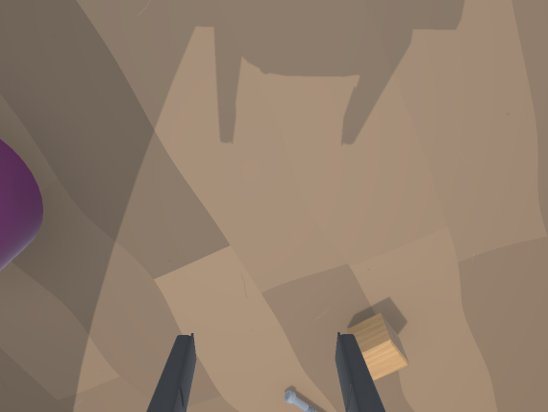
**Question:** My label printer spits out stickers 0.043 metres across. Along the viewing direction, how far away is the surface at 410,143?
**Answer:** ~0.181 metres

